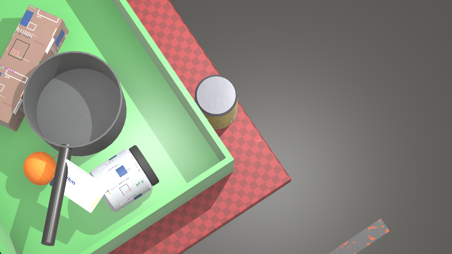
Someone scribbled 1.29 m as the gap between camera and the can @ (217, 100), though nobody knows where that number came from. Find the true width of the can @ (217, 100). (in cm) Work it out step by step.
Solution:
Depth ~ 155.1 cm
Edge pixels: (201, 111), (236, 88)
Apparent size = sqrt((236 - 201)**2 + (111 - 88)**2) = 42 px
Focal length ~ 920 px
Actual size = depth * apparent size / focal length = 155.1 * 42 / 920 = 7.1 cm
